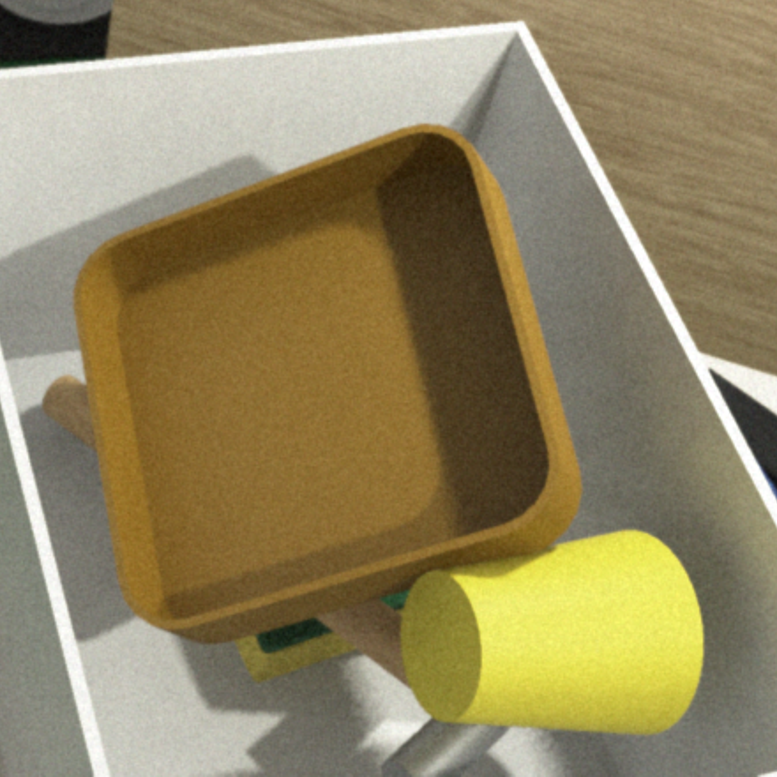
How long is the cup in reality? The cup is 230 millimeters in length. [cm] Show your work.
Actual size = 23.0 cm (from the question)
Answer: 23.0 cm
